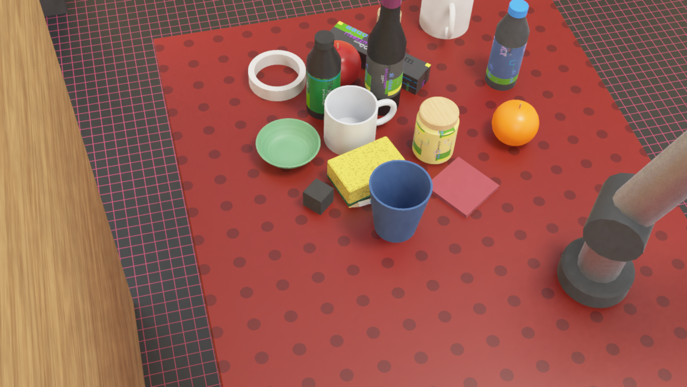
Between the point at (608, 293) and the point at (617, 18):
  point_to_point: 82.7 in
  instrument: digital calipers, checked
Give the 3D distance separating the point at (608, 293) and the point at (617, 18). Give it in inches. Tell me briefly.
That's given as 82.7 in.
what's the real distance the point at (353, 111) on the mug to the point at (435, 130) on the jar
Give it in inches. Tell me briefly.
Straight line: 7.1 in.
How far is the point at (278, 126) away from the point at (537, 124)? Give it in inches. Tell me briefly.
It comes to 17.5 in.
